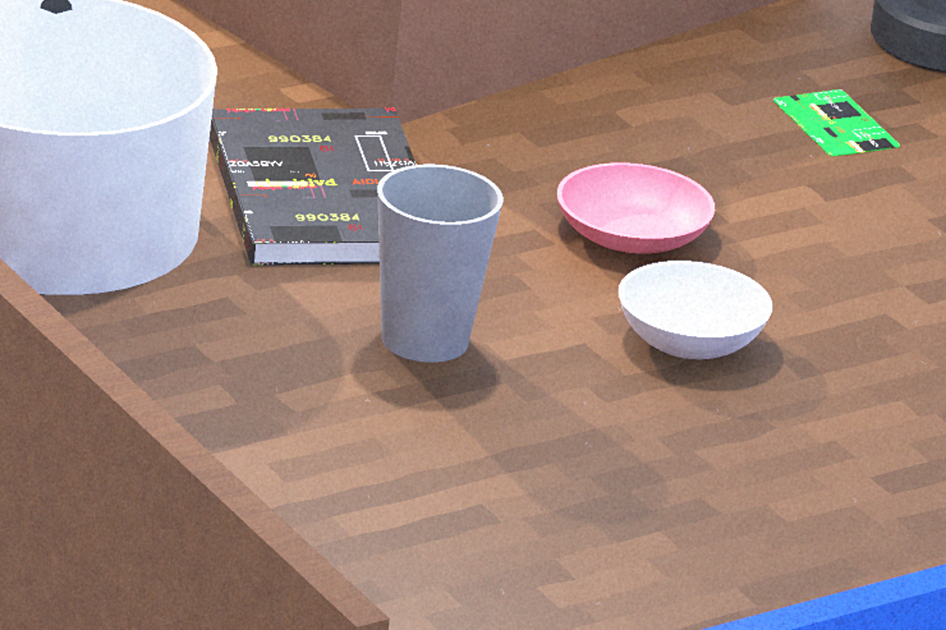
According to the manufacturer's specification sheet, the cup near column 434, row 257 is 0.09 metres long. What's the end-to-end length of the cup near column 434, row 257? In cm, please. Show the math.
Actual size ≈ 9.0 cm (your figure)
No estimate is needed, so the answer is 9.0 cm.
